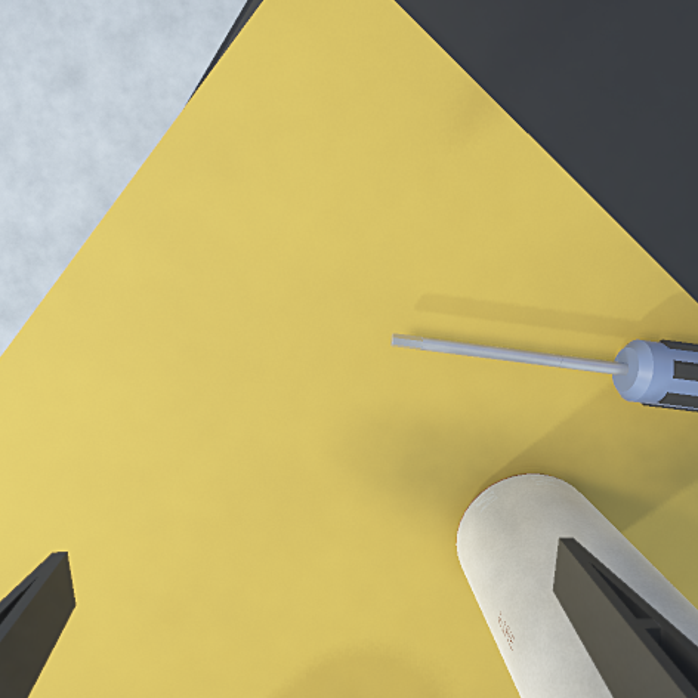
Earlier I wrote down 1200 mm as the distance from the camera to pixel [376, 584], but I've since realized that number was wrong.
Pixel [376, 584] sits 225 mm from the camera.
